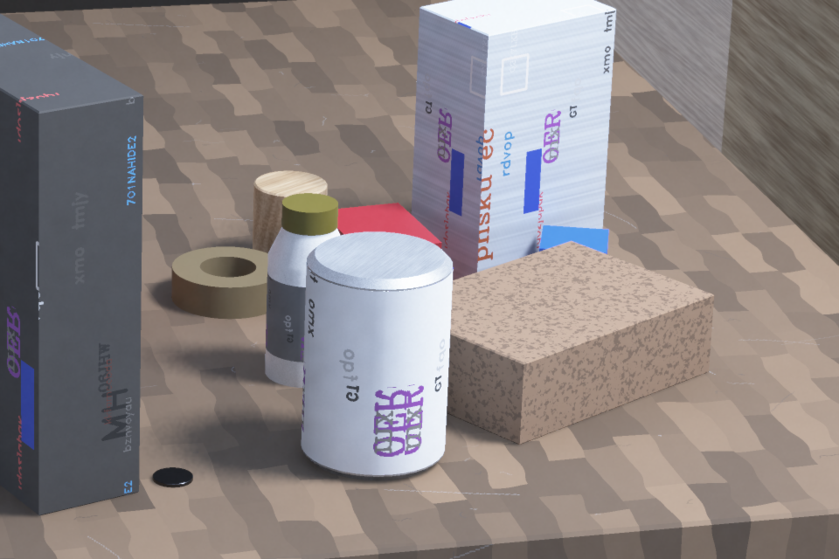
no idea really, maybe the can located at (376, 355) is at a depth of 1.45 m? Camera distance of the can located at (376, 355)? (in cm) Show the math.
Physical size ≈ 7.3 cm
Endpoints: (304, 353), (448, 358)
Size in the image = √((448 - 304)² + (358 - 353)²) = 144 px
Focal length ≈ 3610 px
Distance from the camera = focal length · physical size / size in the image = 3610 · 7.3 / 144 = 183.0 cm
